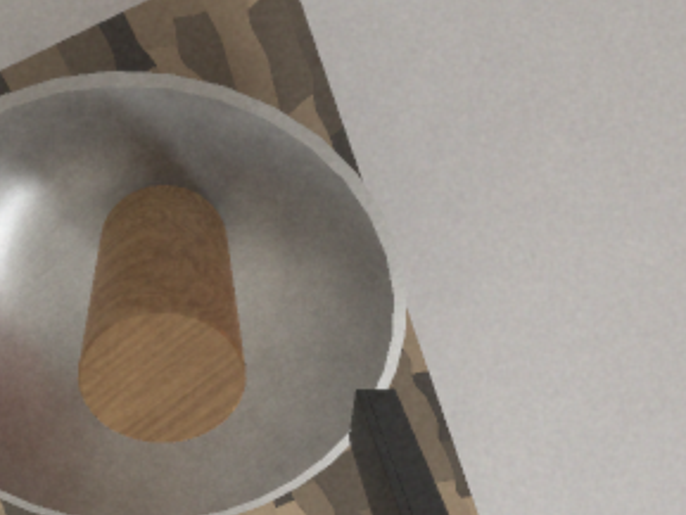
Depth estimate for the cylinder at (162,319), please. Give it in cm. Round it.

The cylinder at (162,319) has a depth from the camera of 15 cm.

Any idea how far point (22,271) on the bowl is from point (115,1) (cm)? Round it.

The segment joining point (22,271) on the bowl and point (115,1) has a length of 8 cm.

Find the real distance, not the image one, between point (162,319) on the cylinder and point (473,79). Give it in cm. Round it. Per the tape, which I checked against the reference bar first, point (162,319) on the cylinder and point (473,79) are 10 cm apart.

Going straight from point (162,319) on the cylinder to point (473,79) covers 10 cm.

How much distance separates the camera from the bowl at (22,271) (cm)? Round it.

The distance from the camera to the bowl at (22,271) is 19 cm.

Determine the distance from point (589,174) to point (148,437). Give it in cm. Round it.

Straight-line distance, point (589,174) to point (148,437): 13 cm.

